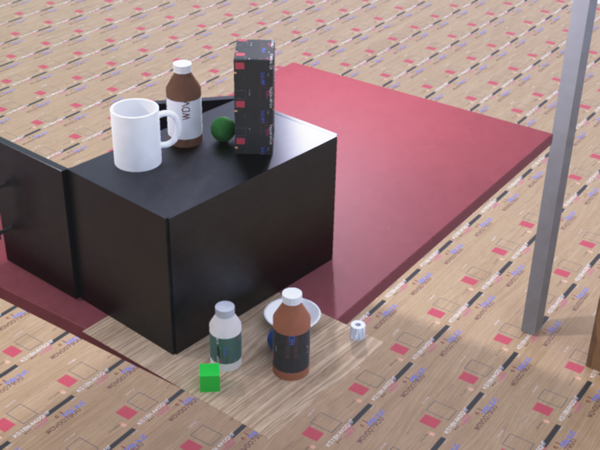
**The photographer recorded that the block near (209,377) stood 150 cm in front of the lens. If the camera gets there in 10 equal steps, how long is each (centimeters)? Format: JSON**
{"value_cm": 15}

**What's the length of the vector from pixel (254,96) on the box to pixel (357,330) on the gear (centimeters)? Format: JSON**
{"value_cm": 41}

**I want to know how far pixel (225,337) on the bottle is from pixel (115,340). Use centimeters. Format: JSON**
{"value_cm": 21}

